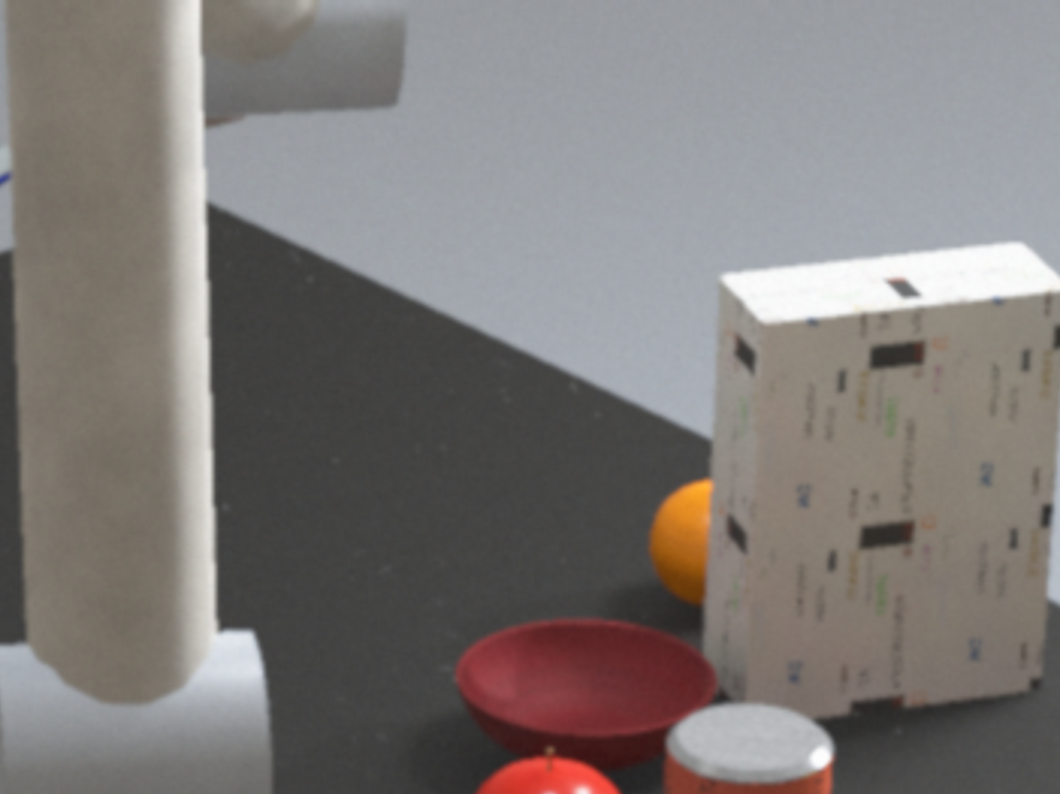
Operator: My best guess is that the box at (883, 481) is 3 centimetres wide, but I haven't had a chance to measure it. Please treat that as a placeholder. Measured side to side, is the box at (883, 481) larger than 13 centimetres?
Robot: Yes.
